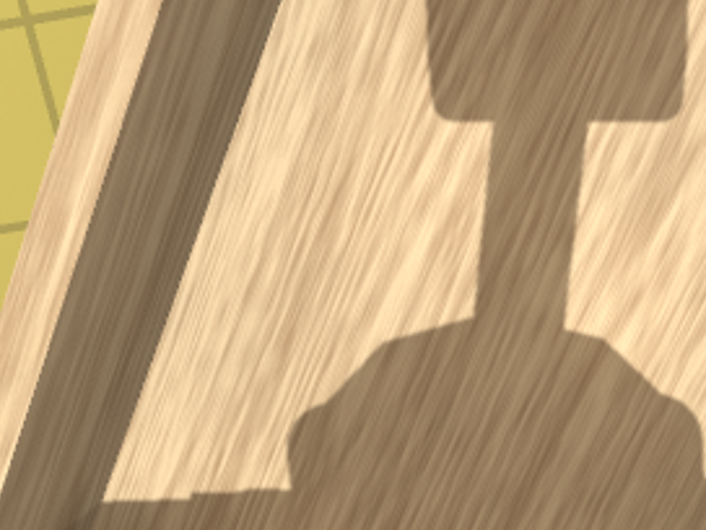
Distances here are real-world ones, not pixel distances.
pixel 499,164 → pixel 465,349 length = 4 centimeters
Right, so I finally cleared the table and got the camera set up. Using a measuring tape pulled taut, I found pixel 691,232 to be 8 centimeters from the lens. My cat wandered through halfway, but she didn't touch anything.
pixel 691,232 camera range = 8 centimeters
